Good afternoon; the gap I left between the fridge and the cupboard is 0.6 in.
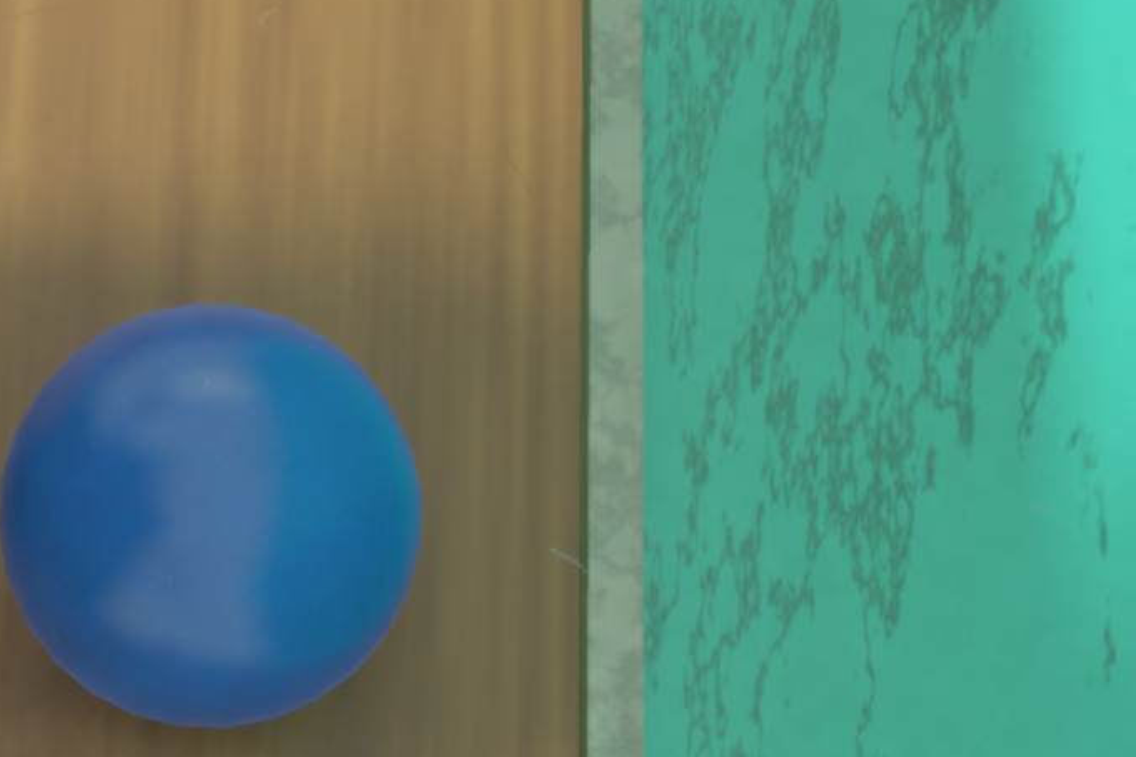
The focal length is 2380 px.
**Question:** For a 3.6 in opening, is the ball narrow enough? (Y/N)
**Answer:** Y

